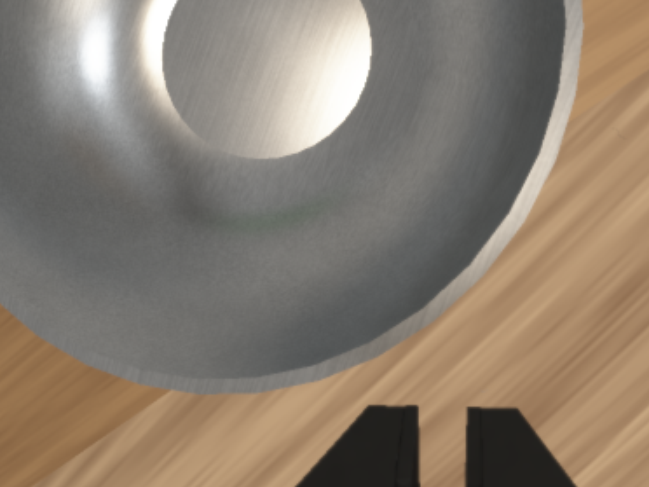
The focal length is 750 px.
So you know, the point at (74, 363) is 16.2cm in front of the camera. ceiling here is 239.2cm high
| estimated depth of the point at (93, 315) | 12.1cm. |
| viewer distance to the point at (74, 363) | 16.2cm. |
